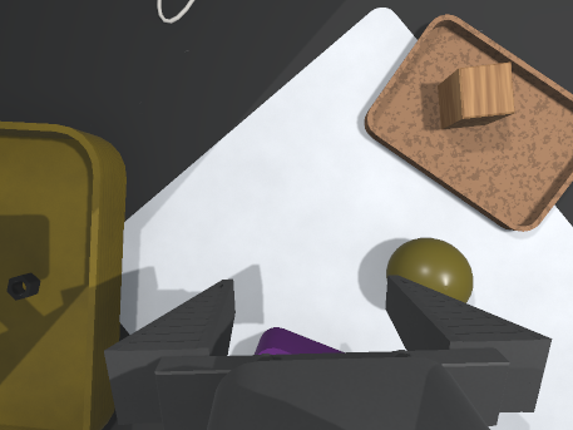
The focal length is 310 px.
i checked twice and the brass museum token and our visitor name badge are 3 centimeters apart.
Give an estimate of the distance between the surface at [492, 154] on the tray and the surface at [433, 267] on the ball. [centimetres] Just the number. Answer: 11
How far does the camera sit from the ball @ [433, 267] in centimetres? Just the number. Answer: 20
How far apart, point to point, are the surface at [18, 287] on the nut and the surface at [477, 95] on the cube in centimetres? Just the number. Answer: 39
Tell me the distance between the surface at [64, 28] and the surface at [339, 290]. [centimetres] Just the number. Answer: 32
